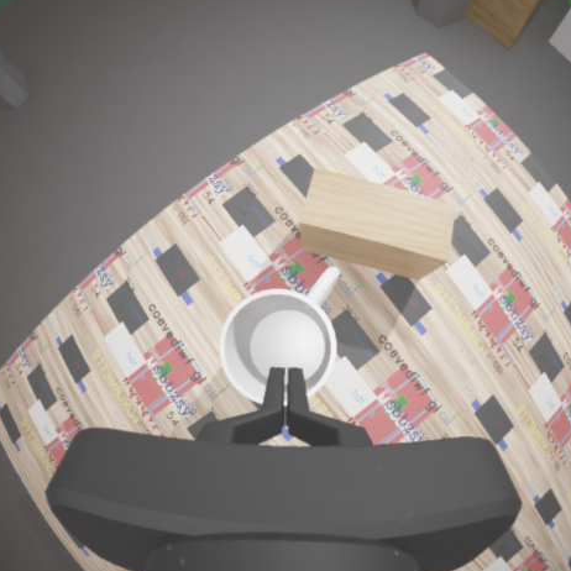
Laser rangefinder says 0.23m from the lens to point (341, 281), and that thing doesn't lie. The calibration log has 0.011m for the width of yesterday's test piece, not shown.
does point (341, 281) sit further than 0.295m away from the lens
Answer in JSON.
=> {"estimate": false}
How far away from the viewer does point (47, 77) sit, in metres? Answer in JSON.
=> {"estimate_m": 0.943}
